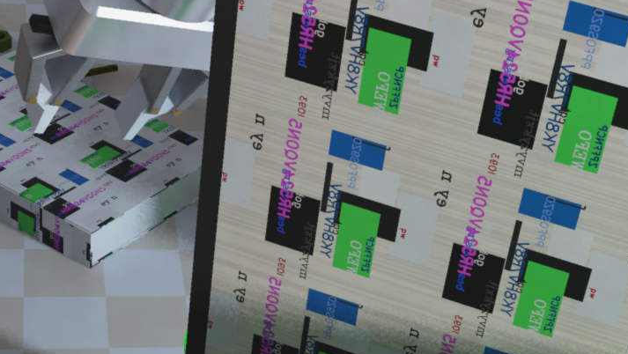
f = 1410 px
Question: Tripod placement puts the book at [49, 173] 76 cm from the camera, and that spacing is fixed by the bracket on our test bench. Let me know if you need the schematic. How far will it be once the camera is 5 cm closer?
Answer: 71 cm

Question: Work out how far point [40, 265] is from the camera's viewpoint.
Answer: 72.8 cm

